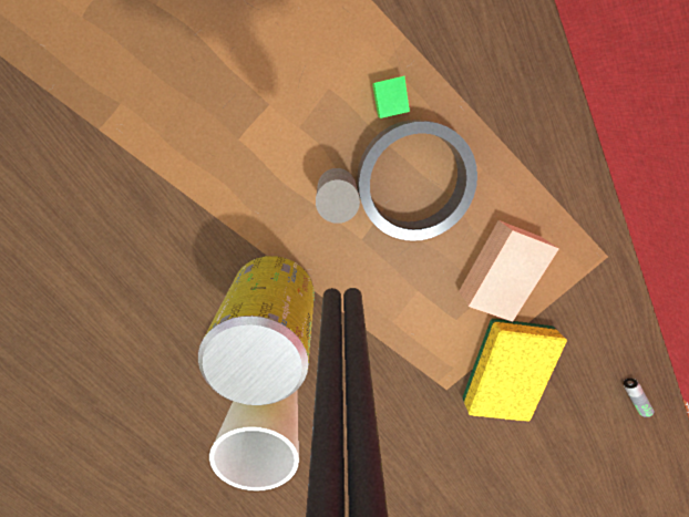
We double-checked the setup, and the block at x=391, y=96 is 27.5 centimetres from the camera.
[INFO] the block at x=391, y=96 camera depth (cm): 27.5
